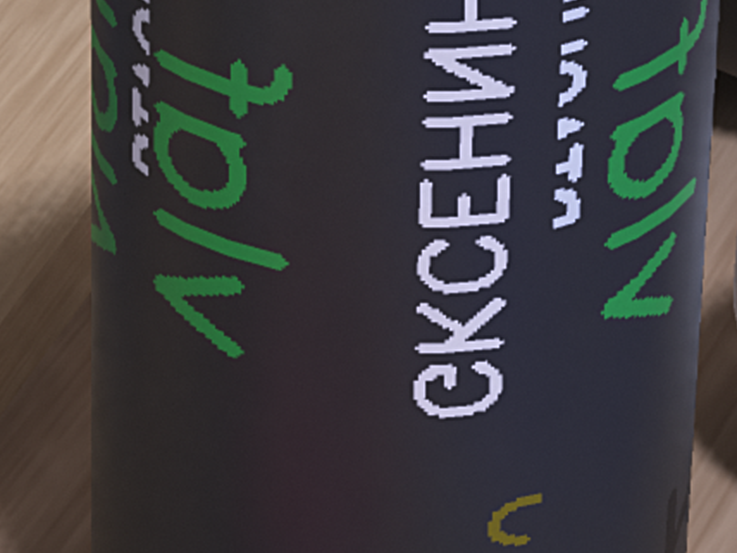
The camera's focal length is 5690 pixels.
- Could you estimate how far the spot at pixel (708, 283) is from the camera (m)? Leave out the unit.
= 0.736
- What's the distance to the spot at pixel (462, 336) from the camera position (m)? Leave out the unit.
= 0.583
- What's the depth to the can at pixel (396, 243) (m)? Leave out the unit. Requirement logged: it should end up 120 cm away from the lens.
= 0.576
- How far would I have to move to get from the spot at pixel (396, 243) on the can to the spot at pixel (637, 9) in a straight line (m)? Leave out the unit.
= 0.034
